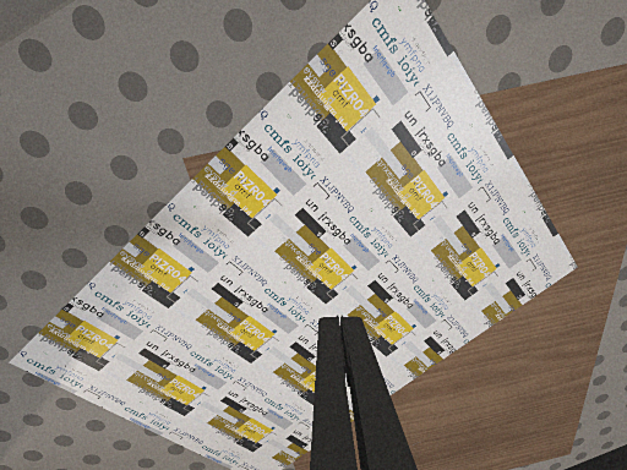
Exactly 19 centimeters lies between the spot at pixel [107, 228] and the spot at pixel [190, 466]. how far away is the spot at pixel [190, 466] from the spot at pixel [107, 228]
19 centimeters
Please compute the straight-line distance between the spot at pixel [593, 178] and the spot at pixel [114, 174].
approximately 24.1 centimeters
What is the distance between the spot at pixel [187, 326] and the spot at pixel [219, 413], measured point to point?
approximately 7.5 centimeters
